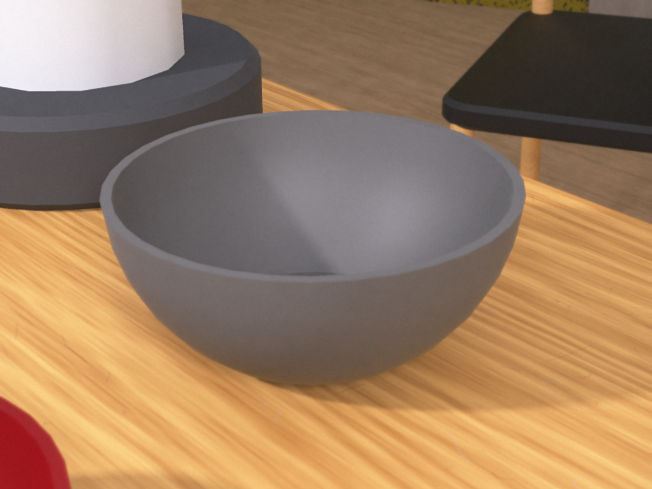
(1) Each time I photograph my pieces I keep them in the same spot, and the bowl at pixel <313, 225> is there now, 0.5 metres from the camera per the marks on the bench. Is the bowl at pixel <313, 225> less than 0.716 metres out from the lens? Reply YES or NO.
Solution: YES
